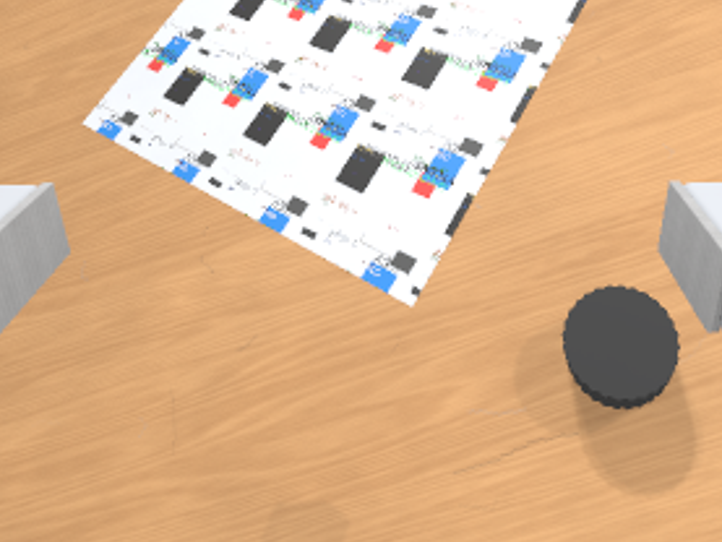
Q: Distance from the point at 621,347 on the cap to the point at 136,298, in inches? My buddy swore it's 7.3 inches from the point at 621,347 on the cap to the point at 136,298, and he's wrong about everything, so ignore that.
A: 8.1
